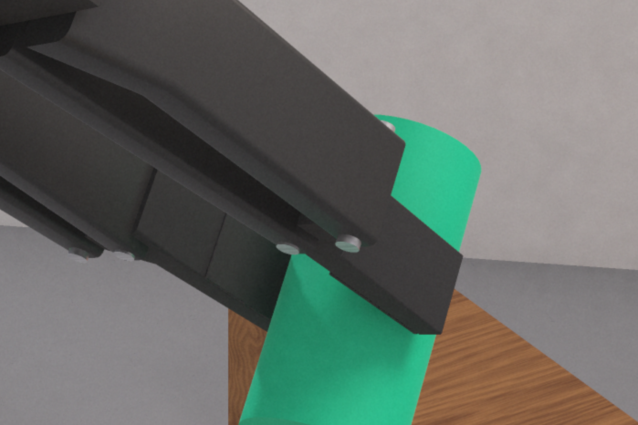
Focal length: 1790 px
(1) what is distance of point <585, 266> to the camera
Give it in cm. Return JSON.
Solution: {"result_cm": 261.1}
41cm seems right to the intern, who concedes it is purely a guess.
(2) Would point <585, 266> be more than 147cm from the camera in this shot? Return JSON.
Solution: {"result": true}
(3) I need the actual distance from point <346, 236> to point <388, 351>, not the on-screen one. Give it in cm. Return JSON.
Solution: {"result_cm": 5}
